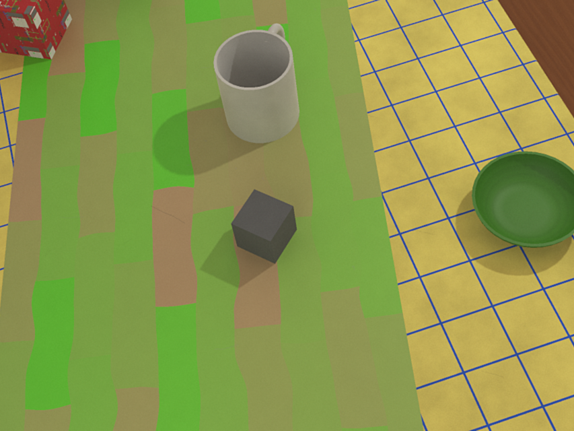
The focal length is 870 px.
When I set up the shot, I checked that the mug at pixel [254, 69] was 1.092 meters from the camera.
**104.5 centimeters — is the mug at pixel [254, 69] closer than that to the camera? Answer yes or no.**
no

